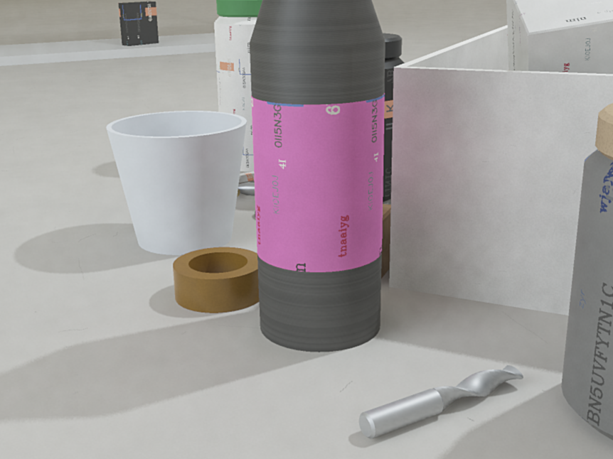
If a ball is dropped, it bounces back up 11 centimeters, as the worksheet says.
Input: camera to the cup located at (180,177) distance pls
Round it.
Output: 47 centimeters
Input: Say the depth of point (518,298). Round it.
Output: 41 centimeters
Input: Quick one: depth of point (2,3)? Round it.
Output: 398 centimeters
